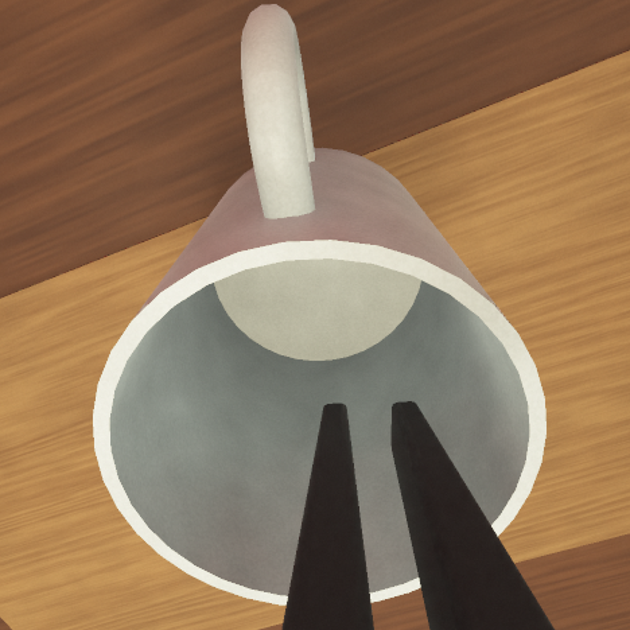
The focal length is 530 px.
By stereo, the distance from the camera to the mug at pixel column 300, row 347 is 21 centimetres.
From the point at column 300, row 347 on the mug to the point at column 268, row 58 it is 13 centimetres.
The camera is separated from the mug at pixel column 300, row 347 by 21 centimetres.
